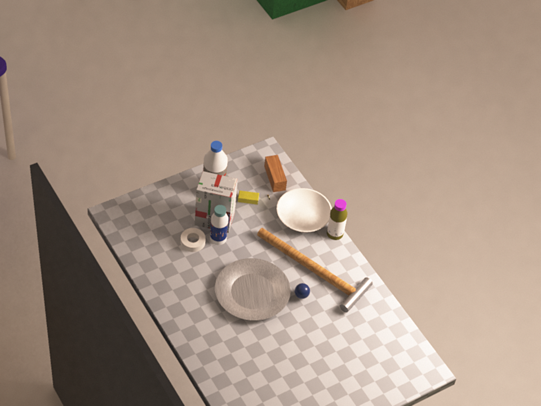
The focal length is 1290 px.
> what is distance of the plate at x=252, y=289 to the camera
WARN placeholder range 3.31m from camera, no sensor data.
About 3.28m.
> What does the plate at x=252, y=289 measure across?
Somewhere near 0.19m.
